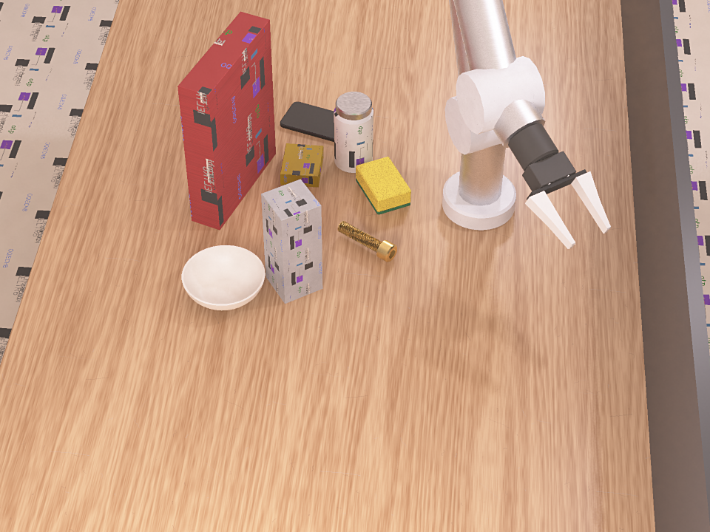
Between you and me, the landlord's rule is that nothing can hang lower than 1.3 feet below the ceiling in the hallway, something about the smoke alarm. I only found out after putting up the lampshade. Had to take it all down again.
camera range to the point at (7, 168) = 12 feet
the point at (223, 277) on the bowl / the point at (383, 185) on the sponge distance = 1 foot
